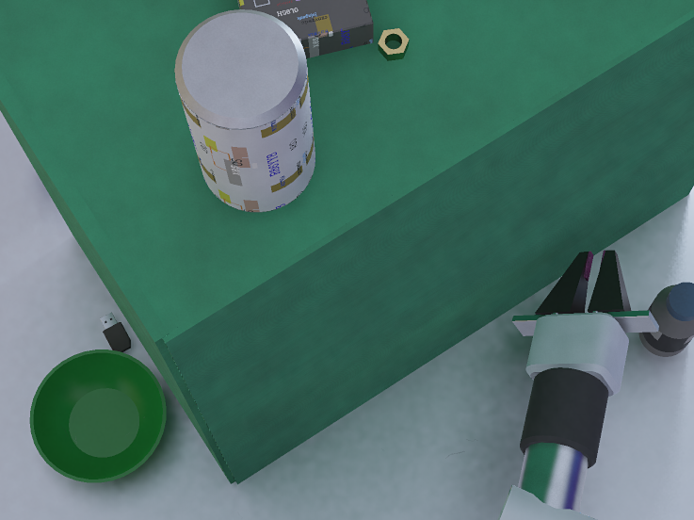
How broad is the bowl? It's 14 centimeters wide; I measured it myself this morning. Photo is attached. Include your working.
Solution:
Physical span = 14.0 cm (your figure)
No estimate is needed, so the answer is 14.0 cm.
